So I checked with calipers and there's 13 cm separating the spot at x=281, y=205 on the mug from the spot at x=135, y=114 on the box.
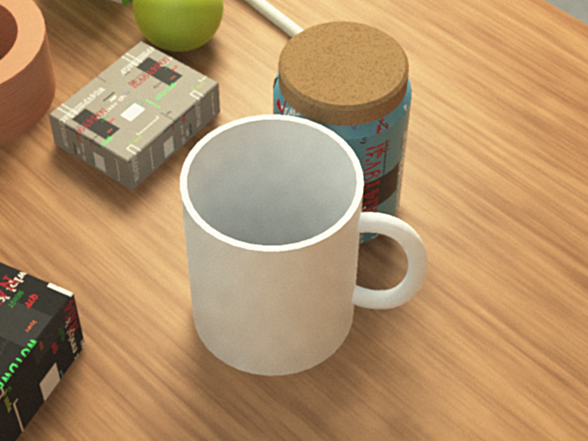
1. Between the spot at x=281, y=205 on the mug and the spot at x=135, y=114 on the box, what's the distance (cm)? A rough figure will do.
13 cm
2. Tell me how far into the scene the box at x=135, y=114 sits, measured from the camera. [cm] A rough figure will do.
~77 cm
